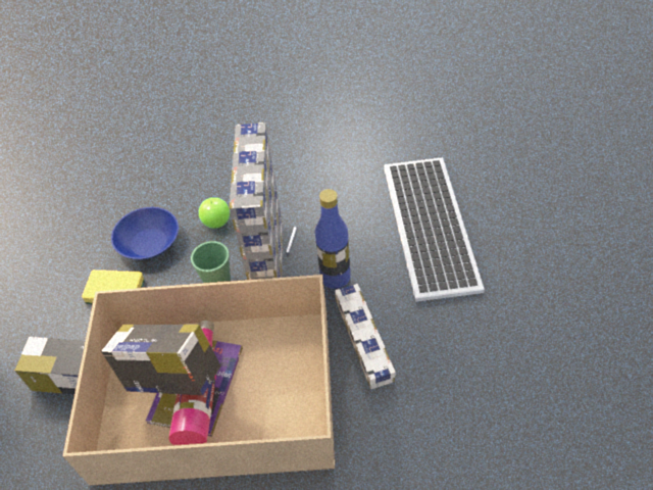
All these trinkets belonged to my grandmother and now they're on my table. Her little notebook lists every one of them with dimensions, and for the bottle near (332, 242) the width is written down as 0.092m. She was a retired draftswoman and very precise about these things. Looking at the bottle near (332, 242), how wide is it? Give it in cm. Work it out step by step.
Real span ≈ 9.2 cm (given)
No estimate is needed, so the answer is 9.2 cm.
